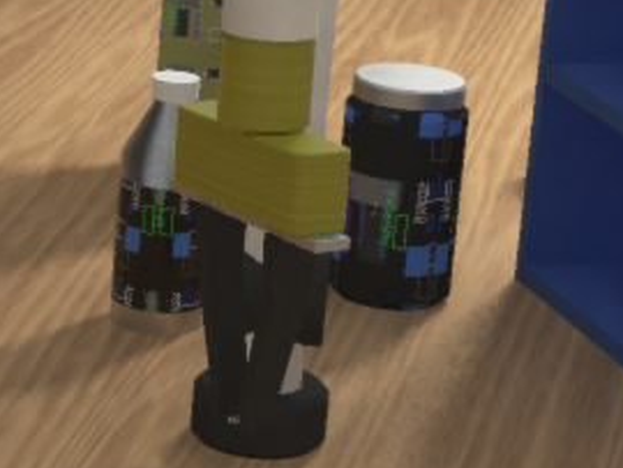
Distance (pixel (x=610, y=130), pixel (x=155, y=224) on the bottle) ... 36 centimetres
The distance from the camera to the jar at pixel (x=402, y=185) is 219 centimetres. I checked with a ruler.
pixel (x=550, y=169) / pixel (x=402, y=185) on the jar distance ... 14 centimetres
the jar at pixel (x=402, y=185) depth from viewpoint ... 219 centimetres
